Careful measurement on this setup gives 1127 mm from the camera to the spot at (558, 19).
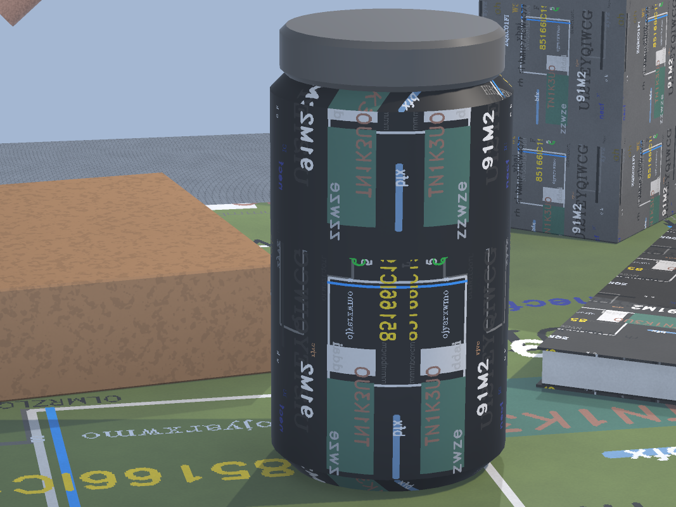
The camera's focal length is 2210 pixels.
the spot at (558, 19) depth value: 1127 mm
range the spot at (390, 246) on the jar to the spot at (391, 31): 76 mm
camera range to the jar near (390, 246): 764 mm
